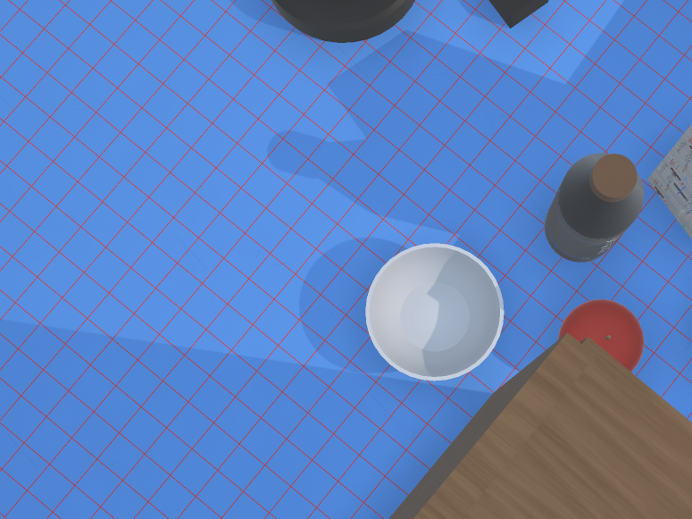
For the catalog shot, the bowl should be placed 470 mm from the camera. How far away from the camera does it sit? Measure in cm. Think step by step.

Physical size ≈ 10.7 cm
Edge pixels: (386, 263), (483, 360)
Size in the image = √((483 − 386)² + (360 − 263)²) = 137 px
Focal length ≈ 1060 px
Depth = focal length × physical size ÷ size in the image = 1060 × 10.7 ÷ 137 = 82.8 cm
